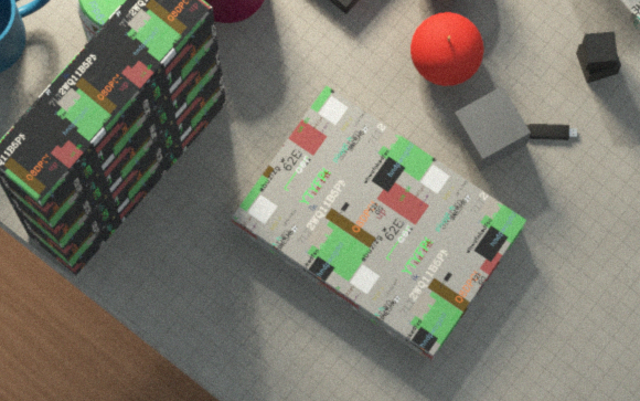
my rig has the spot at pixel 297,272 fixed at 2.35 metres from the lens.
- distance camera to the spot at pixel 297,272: 2.35 metres
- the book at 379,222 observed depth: 2.33 metres
